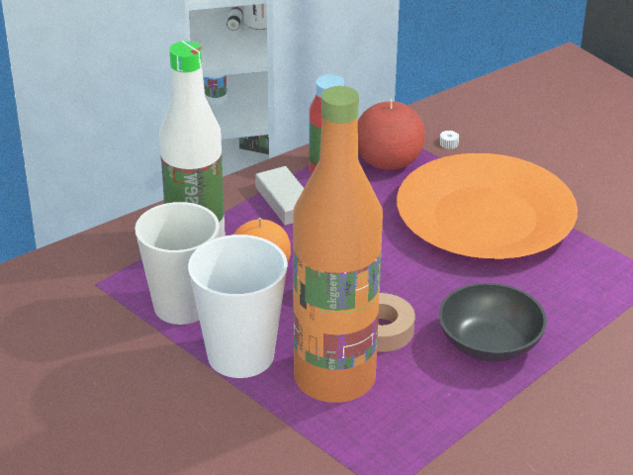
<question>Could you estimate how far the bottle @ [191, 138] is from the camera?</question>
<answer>1.37 meters.</answer>
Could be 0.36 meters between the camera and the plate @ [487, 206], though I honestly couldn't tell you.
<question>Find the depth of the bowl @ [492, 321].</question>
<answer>1.38 meters.</answer>
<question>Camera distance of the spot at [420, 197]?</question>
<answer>1.53 meters.</answer>
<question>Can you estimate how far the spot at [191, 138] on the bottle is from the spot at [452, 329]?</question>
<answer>0.31 meters.</answer>
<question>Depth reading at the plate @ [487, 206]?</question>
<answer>1.53 meters.</answer>
